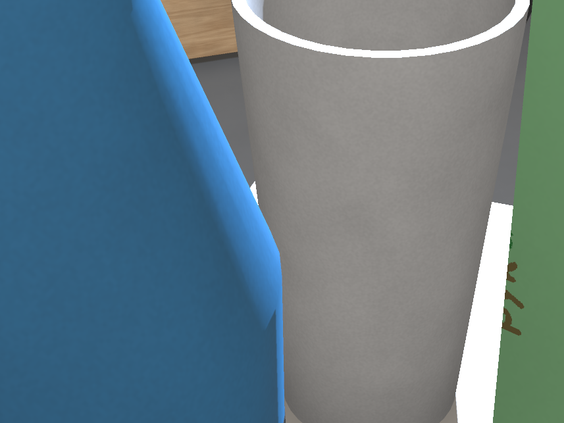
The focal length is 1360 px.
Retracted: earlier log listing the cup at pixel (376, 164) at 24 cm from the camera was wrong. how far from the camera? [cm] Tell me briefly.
Close to 28.9 cm.
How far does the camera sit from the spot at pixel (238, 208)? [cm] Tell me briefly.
About 16.1 cm.
